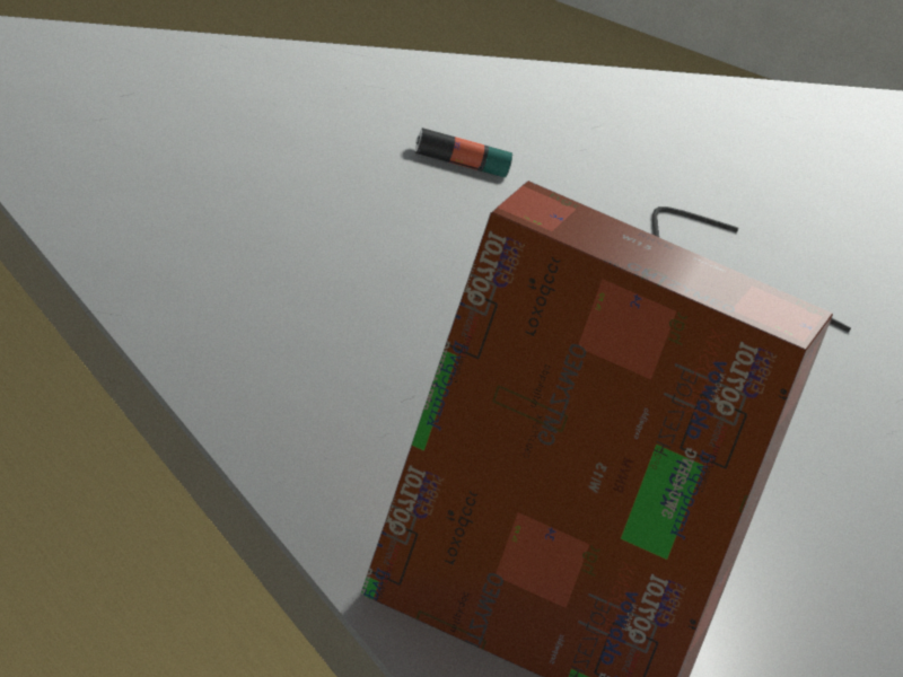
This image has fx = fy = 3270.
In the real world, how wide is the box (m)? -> around 0.17 metres
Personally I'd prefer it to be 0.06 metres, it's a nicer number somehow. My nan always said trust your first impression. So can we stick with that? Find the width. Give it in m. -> around 0.17 metres
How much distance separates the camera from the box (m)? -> around 1.63 metres
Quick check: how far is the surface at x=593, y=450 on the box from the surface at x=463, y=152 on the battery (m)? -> around 0.66 metres
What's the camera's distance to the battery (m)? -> around 2.24 metres
